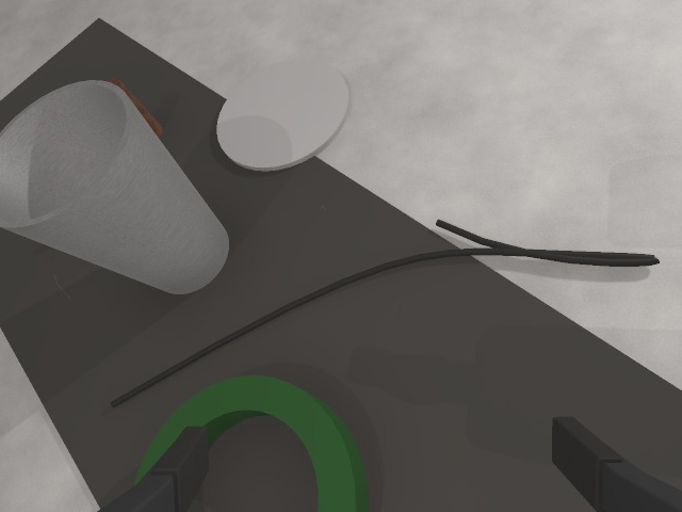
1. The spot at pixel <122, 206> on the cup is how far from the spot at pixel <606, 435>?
0.233 meters
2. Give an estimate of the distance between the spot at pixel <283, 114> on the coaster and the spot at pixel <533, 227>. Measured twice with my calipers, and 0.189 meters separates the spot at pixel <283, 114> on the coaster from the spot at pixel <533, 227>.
0.189 meters
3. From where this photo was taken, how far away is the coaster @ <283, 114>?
0.32 meters
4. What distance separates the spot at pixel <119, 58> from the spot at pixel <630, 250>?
0.445 meters
